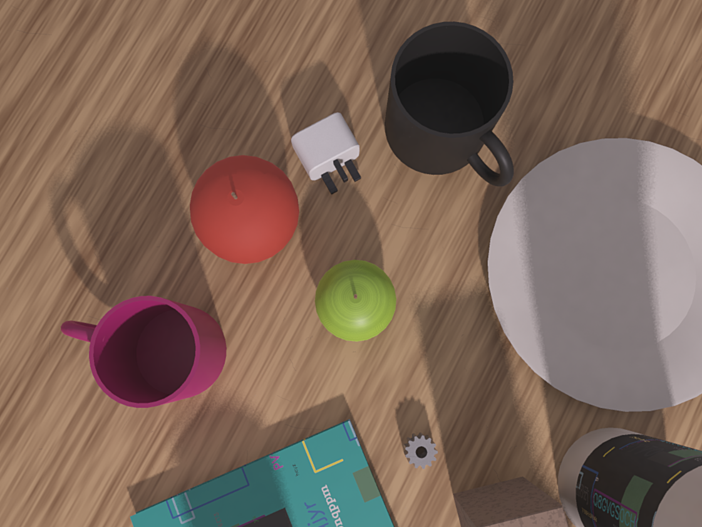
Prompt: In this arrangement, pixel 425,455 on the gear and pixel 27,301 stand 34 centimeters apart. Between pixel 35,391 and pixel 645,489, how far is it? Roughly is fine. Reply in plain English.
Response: I get 44 centimeters.

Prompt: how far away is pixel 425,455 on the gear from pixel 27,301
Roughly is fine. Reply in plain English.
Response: It comes to 34 centimeters.

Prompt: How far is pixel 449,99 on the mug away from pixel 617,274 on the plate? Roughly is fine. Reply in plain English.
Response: 20 centimeters

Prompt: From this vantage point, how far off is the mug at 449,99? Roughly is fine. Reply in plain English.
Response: Depth: 52 centimeters.

